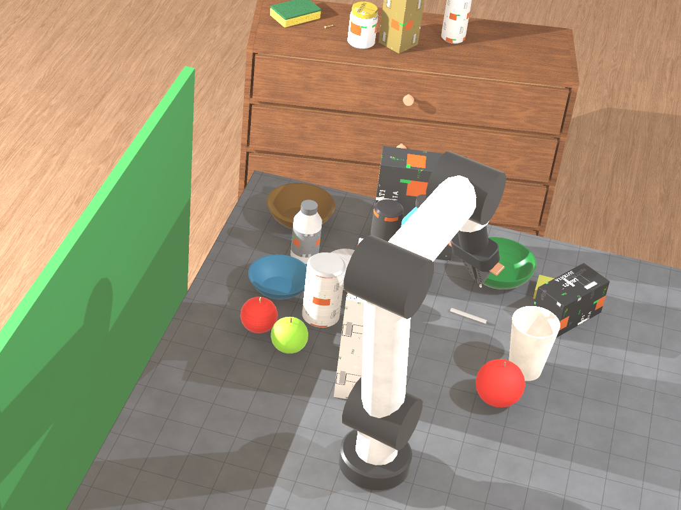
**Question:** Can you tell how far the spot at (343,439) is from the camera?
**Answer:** Its depth is about 2.22 m.

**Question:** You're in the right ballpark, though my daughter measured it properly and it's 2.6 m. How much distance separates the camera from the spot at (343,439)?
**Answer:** 2.6 m from the camera.

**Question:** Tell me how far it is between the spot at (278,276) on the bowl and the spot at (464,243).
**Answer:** I get 0.52 m.

